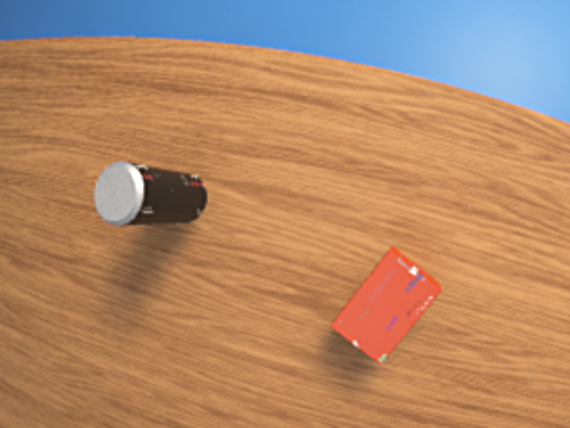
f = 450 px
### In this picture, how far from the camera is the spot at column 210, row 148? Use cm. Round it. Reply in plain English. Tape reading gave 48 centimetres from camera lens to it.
The depth is 48 centimetres.

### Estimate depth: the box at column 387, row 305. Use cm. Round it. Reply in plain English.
37 centimetres from the camera.

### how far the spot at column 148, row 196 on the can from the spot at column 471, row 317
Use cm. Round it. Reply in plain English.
32 centimetres

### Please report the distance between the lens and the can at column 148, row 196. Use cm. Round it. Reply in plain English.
The depth is 36 centimetres.

